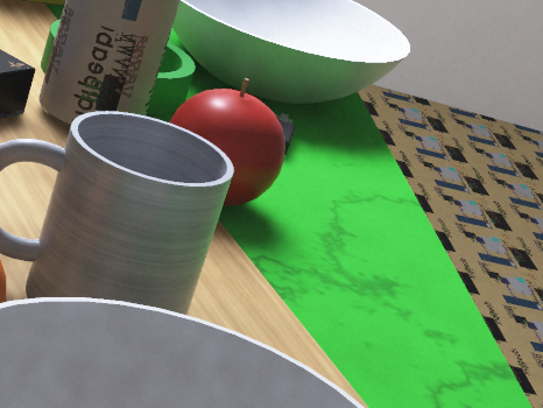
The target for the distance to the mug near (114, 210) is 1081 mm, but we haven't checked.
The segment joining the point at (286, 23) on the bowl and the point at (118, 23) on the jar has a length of 304 mm.
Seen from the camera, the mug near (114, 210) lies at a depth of 703 mm.
